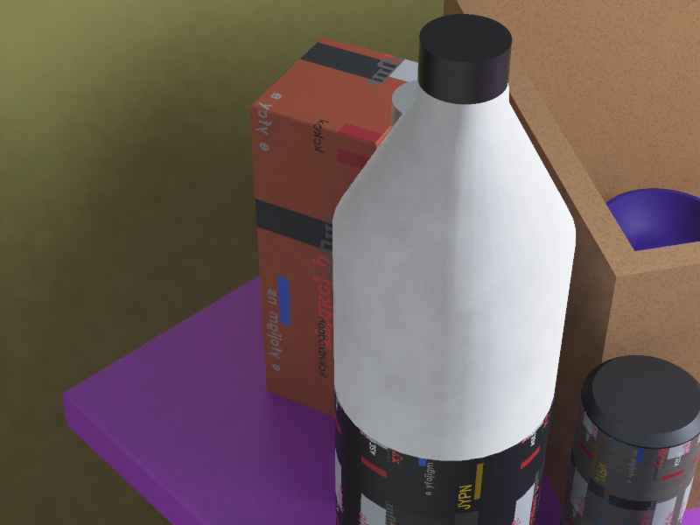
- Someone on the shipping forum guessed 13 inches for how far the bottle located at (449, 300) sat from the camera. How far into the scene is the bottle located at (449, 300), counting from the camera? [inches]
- 17.4 inches
